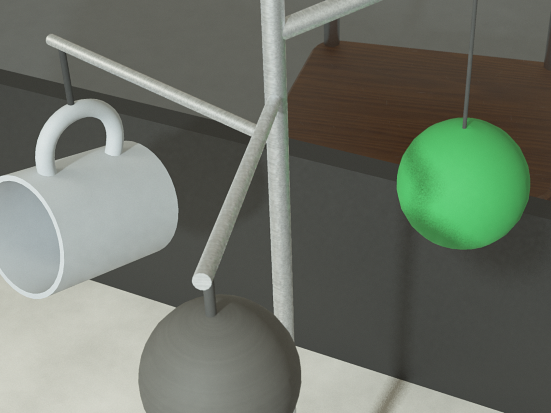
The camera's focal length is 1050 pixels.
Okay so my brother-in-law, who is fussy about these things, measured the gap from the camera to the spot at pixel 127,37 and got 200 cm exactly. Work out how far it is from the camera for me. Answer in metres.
2 meters
